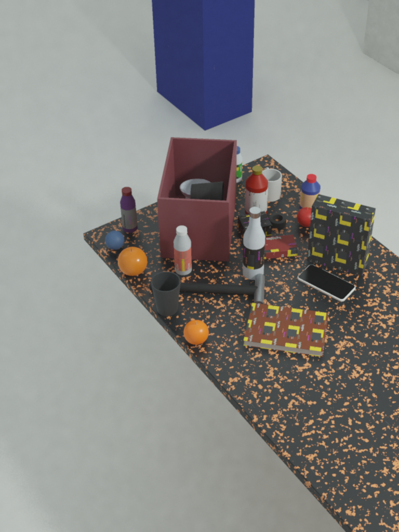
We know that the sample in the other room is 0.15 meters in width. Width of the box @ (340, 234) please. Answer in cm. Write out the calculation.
Depth ≈ 248.9 cm
Opposite edges: (310, 227), (370, 242)
Size in the image = √((370 - 310)² + (242 - 227)²) = 62 px
Focal length ≈ 890 px
Physical size = depth · size in the image / focal length = 248.9 · 62 / 890 = 17.3 cm
